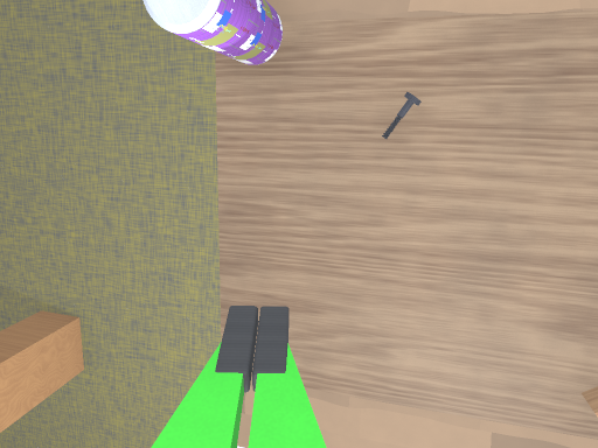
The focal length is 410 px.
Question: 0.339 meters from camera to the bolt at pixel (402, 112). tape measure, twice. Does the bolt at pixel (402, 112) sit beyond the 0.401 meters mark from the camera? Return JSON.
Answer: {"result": false}

